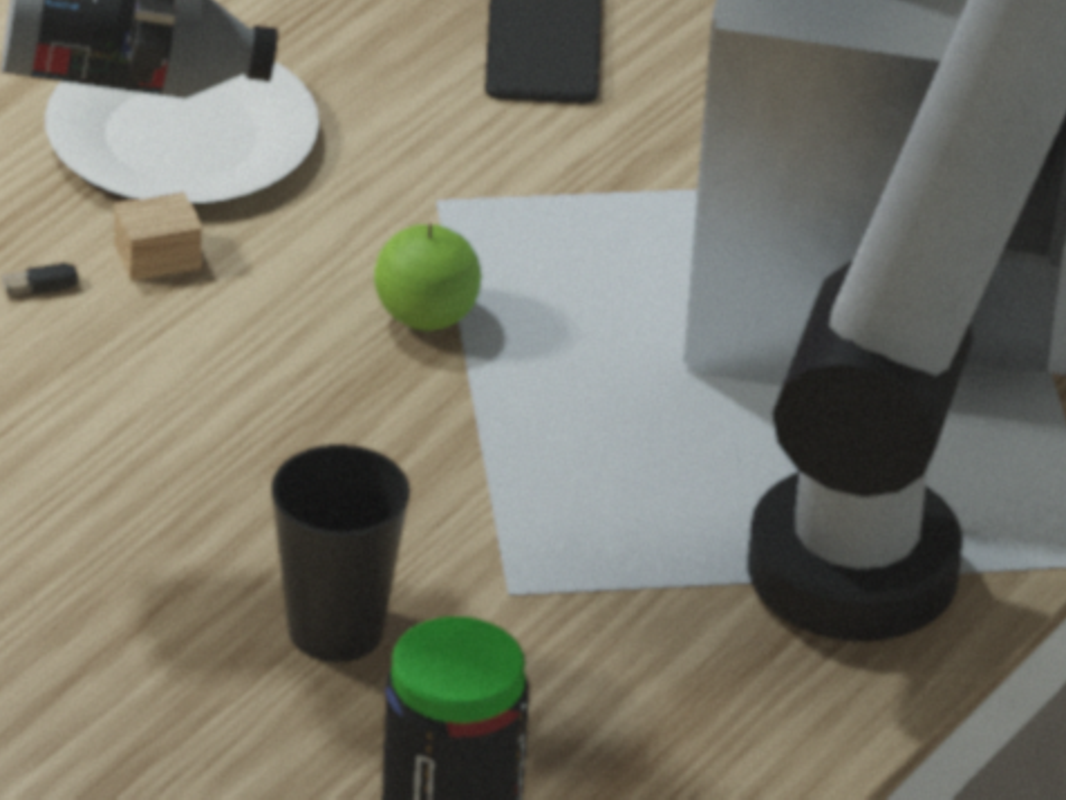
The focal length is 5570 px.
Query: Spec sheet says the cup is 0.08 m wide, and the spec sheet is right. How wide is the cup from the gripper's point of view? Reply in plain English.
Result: 0.08 m
